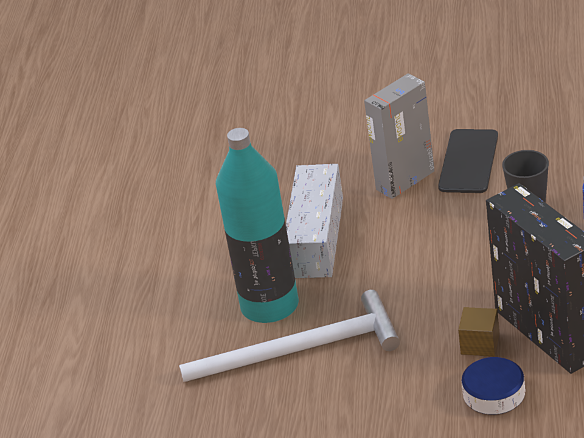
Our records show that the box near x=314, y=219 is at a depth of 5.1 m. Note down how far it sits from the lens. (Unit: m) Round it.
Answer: 5.1 m
